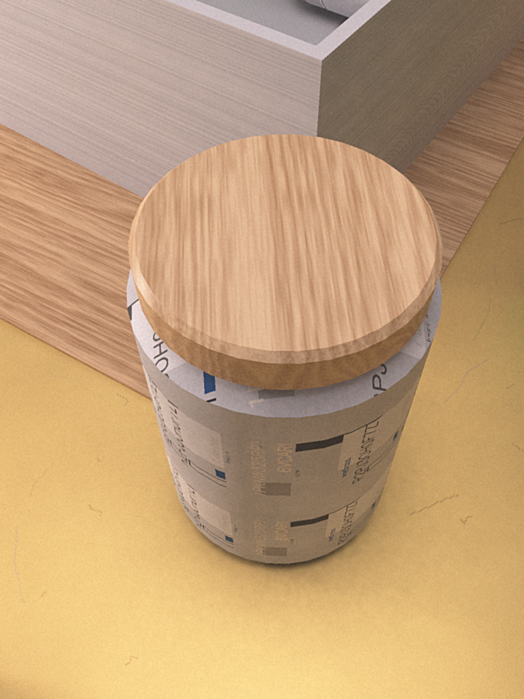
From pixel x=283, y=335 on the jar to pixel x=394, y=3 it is 18.3 cm.
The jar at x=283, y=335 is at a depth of 15.3 cm.
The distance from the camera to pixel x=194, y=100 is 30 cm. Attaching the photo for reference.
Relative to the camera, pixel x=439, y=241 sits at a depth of 17.3 cm.
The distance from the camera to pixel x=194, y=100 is 30 cm.
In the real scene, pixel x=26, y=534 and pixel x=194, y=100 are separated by 19.6 cm, point to point.
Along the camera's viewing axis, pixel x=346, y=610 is 25.4 cm out.
